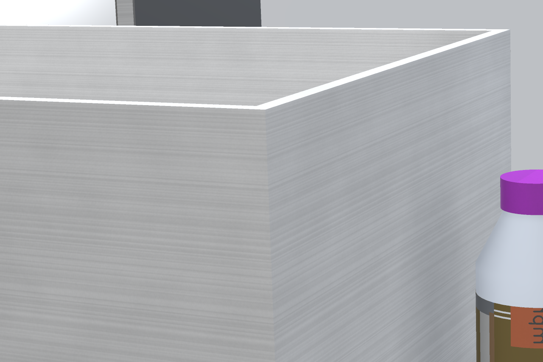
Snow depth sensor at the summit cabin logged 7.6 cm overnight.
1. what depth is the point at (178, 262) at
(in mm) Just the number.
518
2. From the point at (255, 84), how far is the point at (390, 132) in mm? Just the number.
201
